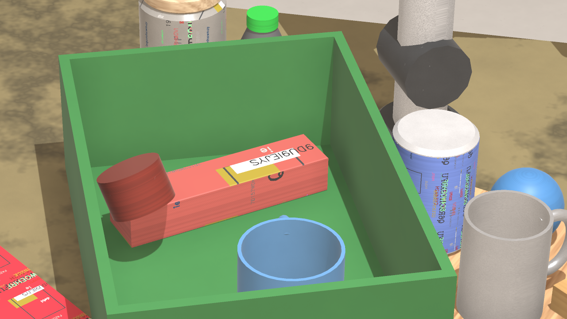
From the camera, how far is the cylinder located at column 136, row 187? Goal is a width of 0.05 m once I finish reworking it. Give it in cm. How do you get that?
Actual span ≈ 5.6 cm
Opposite edges: (105, 200), (166, 174)
Apparent span = sqrt((166 - 105)^2 + (200 - 174)^2) = 66 px
Focal length ≈ 1740 px
Distance from the camera = focal length * actual span / apparent span = 1740 * 5.6 / 66 = 147.6 cm
